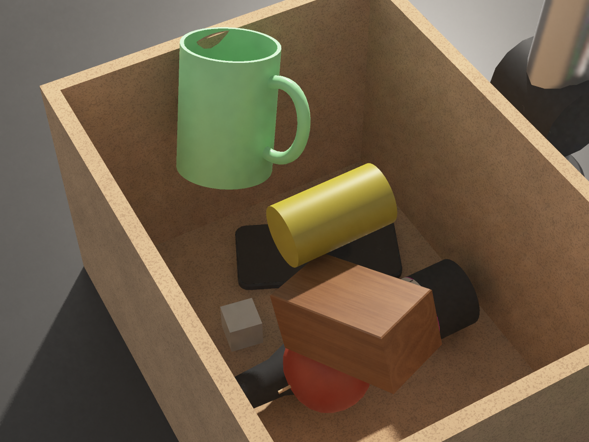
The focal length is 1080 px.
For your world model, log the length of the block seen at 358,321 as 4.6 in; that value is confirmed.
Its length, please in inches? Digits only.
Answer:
4.6
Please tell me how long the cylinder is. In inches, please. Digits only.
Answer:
3.7
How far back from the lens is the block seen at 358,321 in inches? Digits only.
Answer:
28.3
